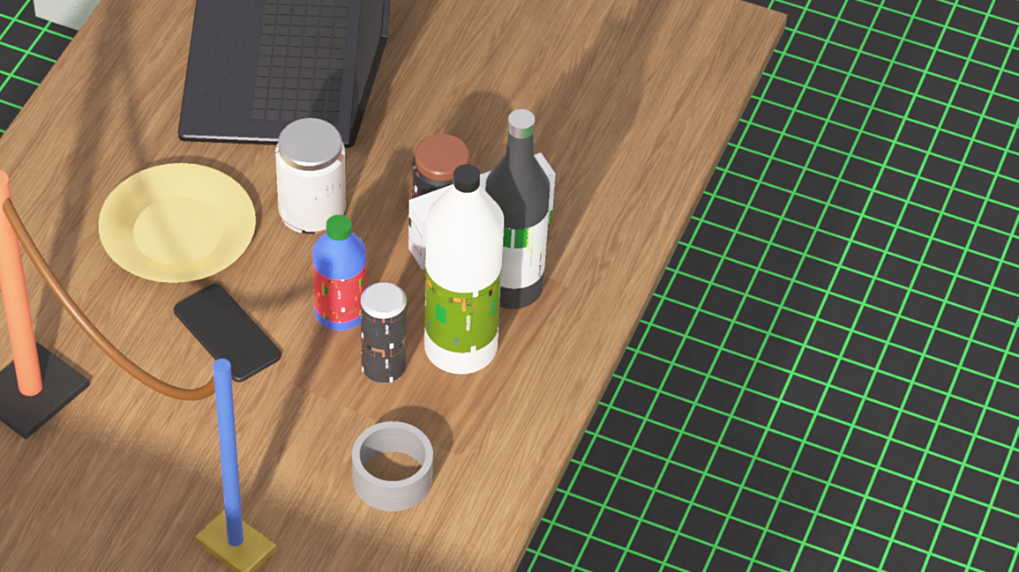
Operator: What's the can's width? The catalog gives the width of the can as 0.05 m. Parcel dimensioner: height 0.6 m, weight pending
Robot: 0.05 m.
